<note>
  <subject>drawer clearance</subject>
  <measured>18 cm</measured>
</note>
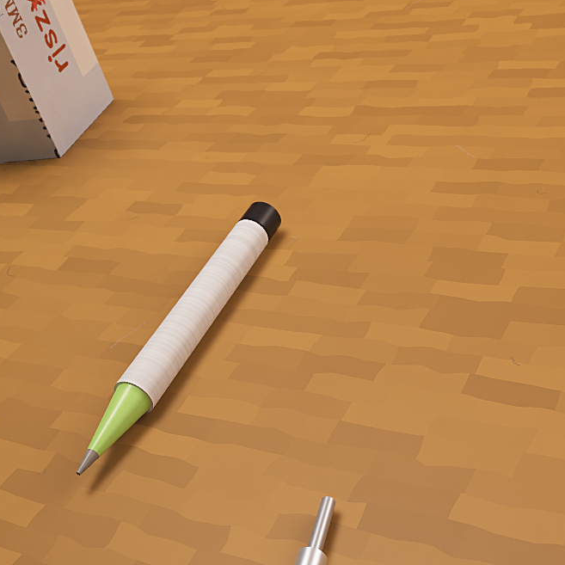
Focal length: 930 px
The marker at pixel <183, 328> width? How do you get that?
Distance ~ 31.9 cm
Endpoints: (158, 328), (191, 352)
Size in pixels = sqrt((191 - 158)**2 + (352 - 328)**2) = 41 px
Real size = distance * size in pixels / focal length = 31.9 * 41 / 930 = 1.4 cm
